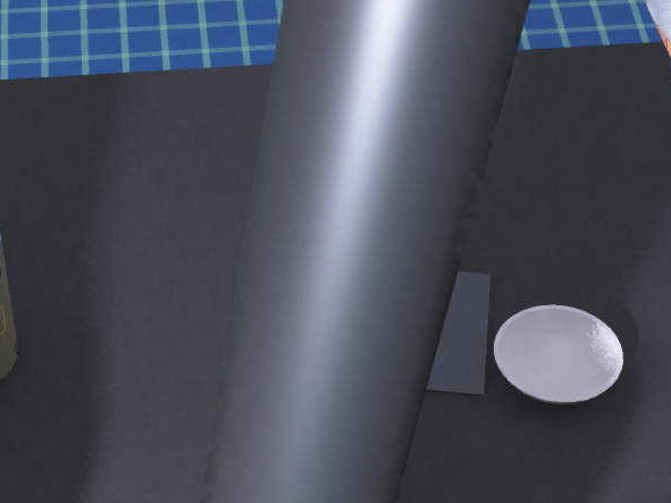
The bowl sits 119 cm from the camera.
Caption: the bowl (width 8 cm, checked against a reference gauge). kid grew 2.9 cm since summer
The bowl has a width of 8 cm.
